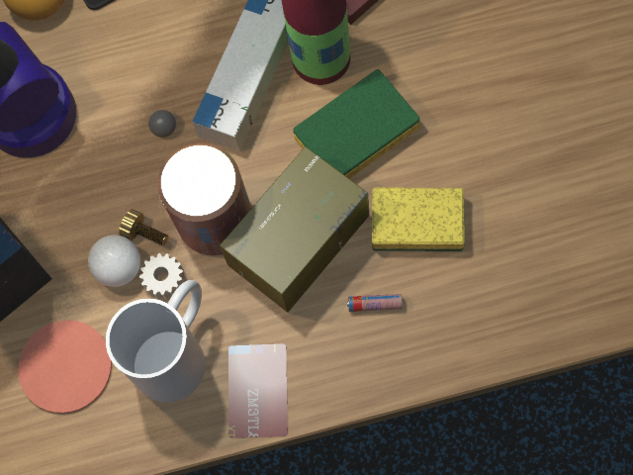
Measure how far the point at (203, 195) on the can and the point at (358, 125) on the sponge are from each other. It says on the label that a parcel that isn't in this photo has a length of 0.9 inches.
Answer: Taking depth into account, the point at (203, 195) on the can and the point at (358, 125) on the sponge are 7.4 inches apart.
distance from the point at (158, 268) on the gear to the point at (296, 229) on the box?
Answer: The point at (158, 268) on the gear and the point at (296, 229) on the box are 5.7 inches apart.
